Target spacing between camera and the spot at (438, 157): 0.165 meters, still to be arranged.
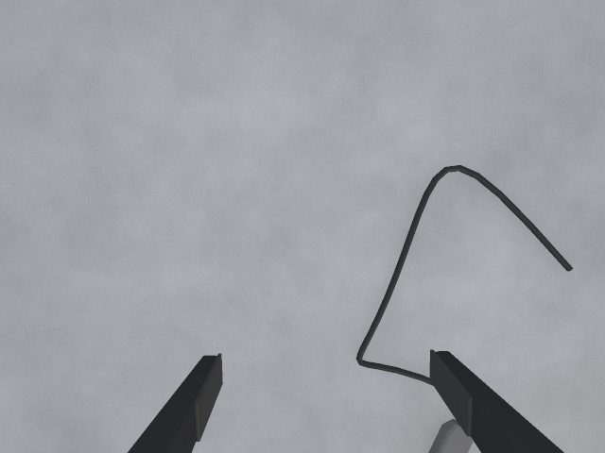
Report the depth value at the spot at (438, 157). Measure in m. Somewhere near 0.2 meters.
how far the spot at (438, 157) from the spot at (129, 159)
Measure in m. About 0.167 meters.
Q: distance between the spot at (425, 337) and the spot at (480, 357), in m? roughly 0.036 meters
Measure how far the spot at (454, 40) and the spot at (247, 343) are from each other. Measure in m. It comes to 0.201 meters.
